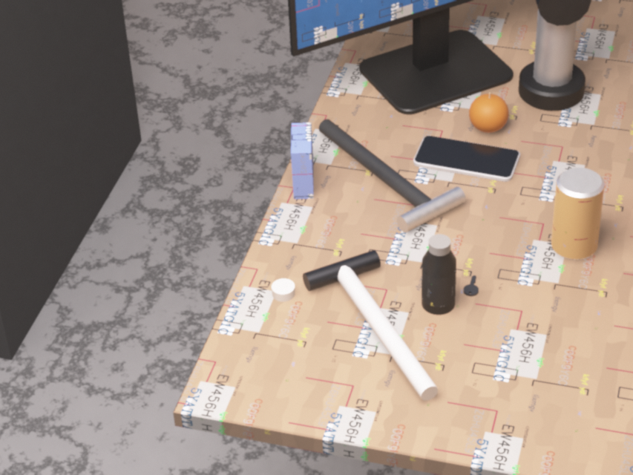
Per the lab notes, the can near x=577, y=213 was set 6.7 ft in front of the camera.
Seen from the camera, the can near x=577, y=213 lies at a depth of 6.7 ft.
